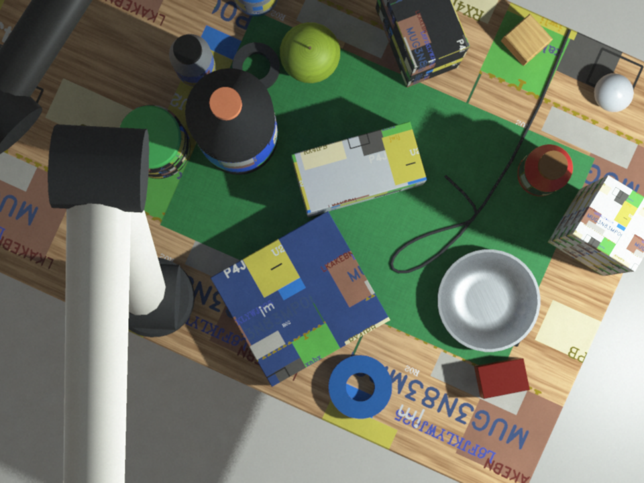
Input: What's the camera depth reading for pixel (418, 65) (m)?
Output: ~1.9 m
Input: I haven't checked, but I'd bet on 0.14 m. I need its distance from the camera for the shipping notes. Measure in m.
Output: ~1.9 m
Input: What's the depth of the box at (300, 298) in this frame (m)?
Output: ~2 m
